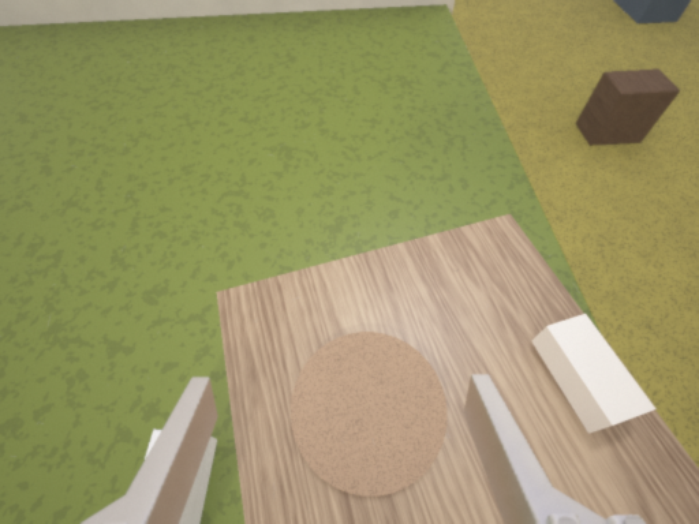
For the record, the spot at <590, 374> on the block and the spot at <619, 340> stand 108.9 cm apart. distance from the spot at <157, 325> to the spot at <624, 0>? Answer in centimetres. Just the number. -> 325.3
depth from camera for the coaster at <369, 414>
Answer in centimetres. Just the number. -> 28.6
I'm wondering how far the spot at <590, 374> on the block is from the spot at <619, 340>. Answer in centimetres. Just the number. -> 108.9
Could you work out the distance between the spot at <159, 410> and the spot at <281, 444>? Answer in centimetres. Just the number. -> 10.4
